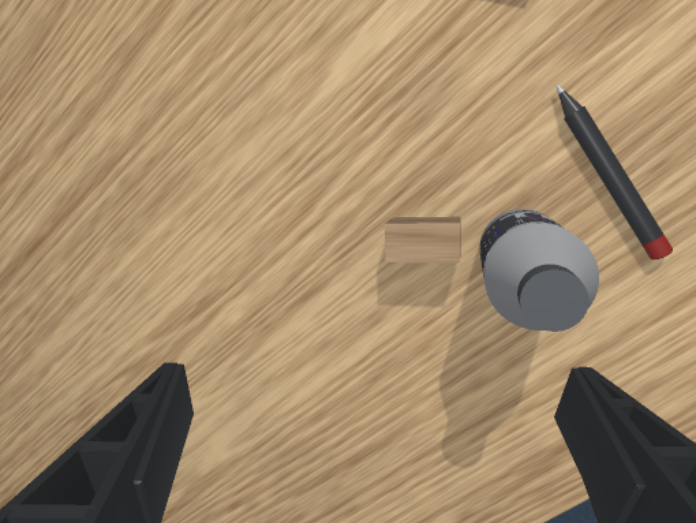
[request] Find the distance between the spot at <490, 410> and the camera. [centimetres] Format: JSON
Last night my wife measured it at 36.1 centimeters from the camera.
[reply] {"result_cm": 36.1}
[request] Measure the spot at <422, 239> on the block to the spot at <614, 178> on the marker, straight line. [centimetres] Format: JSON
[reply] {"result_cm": 12.1}
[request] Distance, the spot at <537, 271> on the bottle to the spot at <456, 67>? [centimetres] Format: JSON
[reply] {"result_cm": 16.9}
